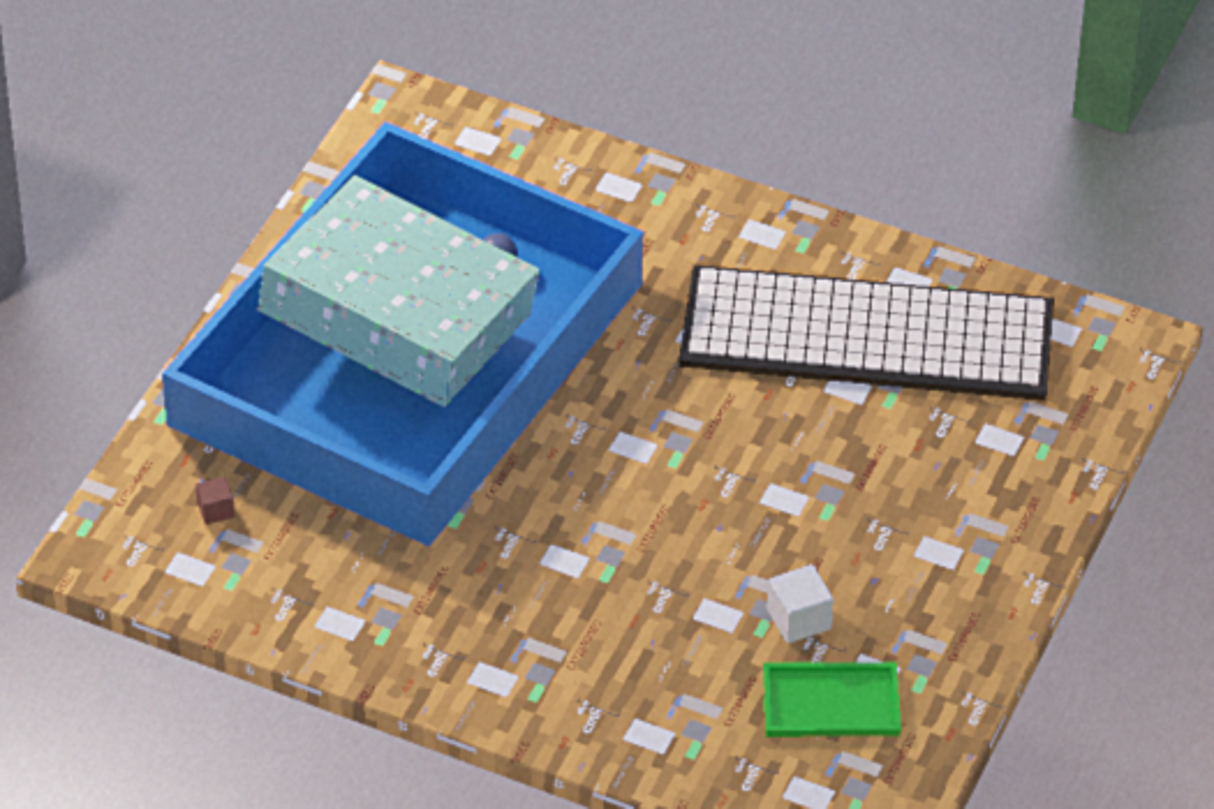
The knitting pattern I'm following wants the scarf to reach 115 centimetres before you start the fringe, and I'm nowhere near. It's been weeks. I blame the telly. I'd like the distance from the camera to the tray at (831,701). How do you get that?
True size ≈ 12.3 cm
Edges: (764, 700), (898, 700)
Size in the image = 898 − 764 = 134 px
Focal length ≈ 4940 px
Depth = focal length × true size / size in the image = 4940 × 12.3 / 134 = 453.4 cm
